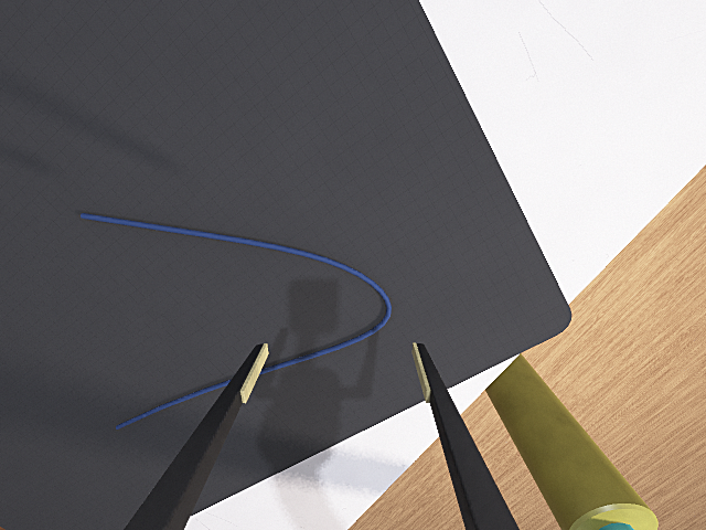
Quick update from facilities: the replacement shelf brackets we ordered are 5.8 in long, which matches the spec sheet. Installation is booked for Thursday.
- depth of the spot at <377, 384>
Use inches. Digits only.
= 10.6
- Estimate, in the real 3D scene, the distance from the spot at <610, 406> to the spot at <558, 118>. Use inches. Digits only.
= 58
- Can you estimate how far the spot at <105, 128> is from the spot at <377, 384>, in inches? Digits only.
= 11.3
